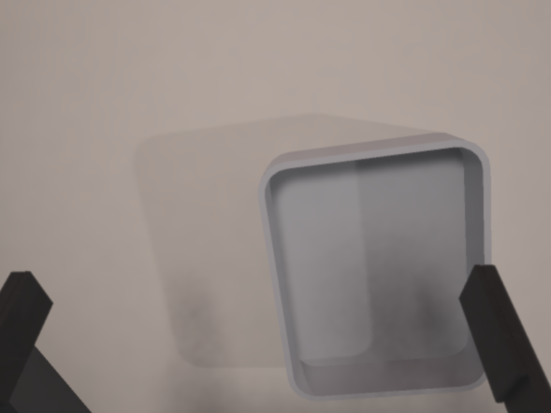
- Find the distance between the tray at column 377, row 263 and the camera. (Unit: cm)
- about 21 centimeters
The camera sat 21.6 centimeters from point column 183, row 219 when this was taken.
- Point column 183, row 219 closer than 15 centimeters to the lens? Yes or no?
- no
